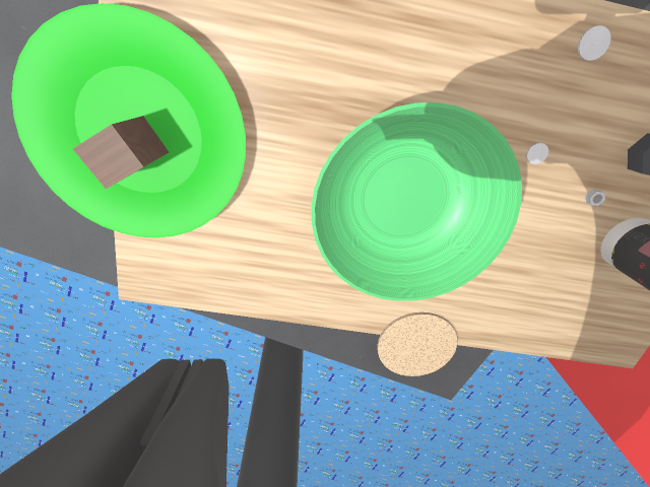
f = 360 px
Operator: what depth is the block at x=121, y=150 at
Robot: 257 millimeters.
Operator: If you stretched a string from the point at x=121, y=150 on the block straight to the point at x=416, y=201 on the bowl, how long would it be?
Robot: 242 millimeters.
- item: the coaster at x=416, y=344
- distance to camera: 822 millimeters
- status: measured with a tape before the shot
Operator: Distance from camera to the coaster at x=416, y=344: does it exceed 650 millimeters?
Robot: Yep.
